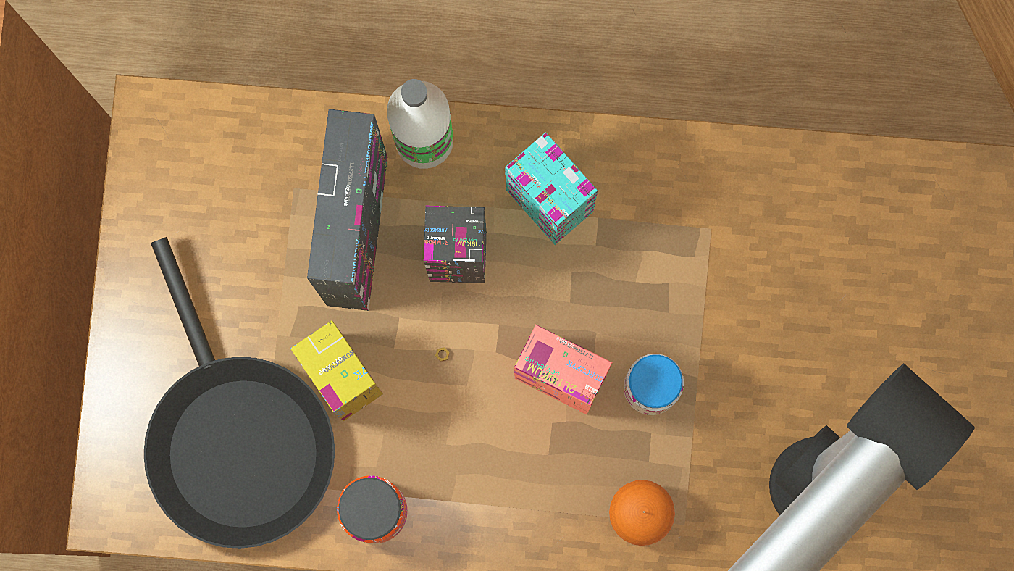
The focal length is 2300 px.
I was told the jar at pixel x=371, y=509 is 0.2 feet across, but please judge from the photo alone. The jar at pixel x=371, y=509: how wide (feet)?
The physical width of the jar at pixel x=371, y=509 comes out to 0.3 feet.

